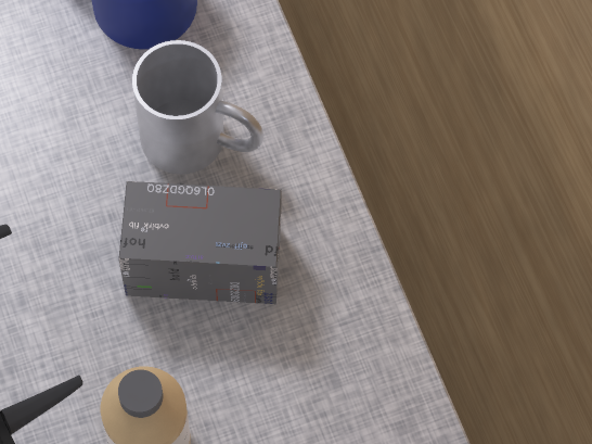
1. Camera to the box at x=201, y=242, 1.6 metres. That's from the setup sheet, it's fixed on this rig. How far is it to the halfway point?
That would be 0.8 metres.
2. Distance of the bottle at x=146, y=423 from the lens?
In camera coordinates, the bottle at x=146, y=423 has a depth of 1.5 metres.
